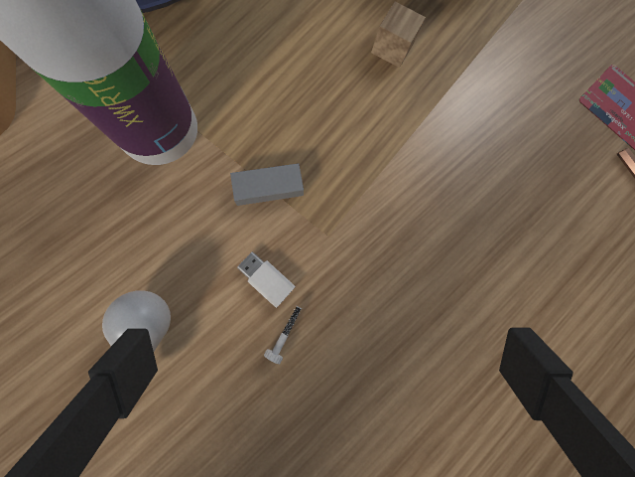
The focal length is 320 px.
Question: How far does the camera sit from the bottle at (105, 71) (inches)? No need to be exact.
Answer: 6

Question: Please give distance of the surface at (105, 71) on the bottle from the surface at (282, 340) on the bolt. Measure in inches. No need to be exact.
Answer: 7

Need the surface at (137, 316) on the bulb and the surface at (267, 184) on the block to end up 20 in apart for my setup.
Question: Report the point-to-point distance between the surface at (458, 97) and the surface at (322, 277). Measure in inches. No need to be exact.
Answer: 7

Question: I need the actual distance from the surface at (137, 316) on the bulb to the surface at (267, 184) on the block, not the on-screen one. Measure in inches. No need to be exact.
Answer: 4

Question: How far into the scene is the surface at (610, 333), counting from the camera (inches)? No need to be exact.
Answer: 9

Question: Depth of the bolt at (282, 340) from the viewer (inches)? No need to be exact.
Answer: 8

